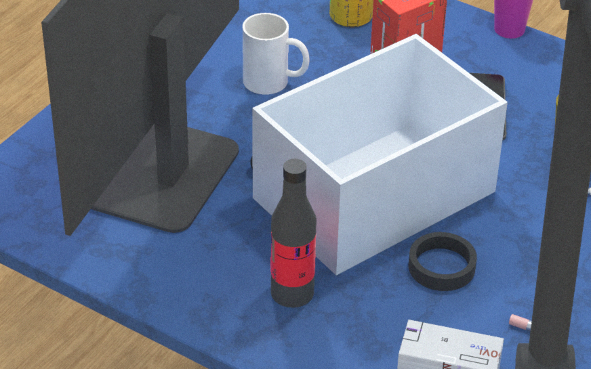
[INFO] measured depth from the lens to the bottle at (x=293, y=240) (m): 2.1
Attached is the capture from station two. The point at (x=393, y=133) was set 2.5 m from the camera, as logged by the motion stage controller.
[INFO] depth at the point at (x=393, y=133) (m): 2.5
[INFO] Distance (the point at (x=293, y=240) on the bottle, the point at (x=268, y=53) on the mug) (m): 0.5
